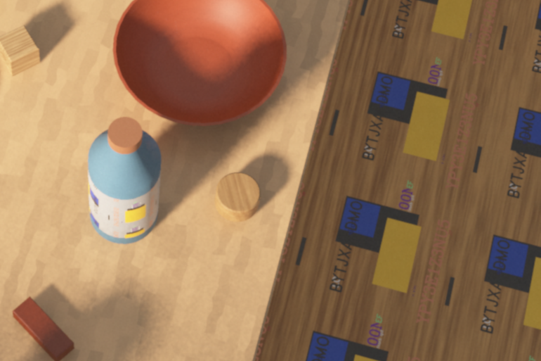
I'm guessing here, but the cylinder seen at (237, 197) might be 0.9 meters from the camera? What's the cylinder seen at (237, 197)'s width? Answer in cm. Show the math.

Depth ≈ 150.6 cm
Edge pixels: (215, 197), (260, 197)
Apparent size = 260 - 215 = 45 px
Focal length ≈ 1580 px
Real size = depth * apparent size / focal length = 150.6 * 45 / 1580 = 4.3 cm
